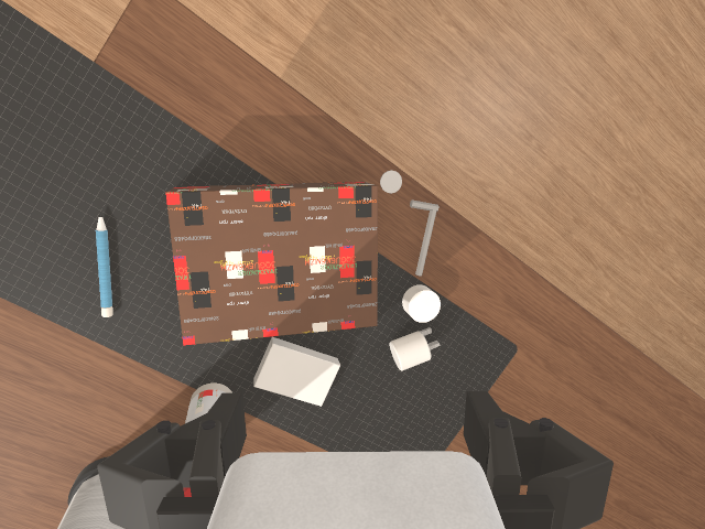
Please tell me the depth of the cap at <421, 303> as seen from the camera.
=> 54.2 centimeters
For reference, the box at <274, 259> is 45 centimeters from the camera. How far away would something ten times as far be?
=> 450 centimeters
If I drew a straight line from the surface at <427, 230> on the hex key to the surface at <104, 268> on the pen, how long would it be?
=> 35.6 centimeters
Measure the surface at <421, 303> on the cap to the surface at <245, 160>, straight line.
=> 26 centimeters
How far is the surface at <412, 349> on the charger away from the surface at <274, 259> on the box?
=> 20.4 centimeters
